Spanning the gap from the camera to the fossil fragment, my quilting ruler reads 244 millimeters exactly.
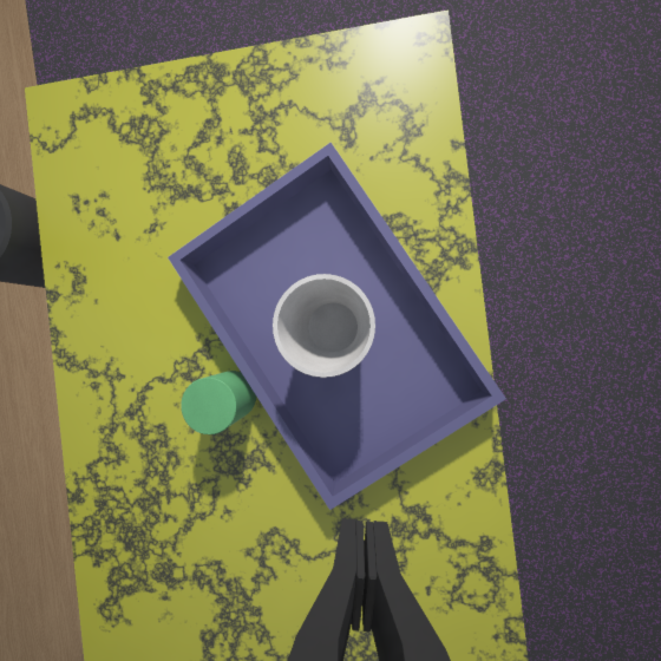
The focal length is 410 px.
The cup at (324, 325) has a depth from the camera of 338 millimeters.
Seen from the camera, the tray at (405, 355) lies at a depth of 335 millimeters.
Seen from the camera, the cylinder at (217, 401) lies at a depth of 295 millimeters.
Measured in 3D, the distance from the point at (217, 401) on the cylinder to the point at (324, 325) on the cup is 104 millimeters.
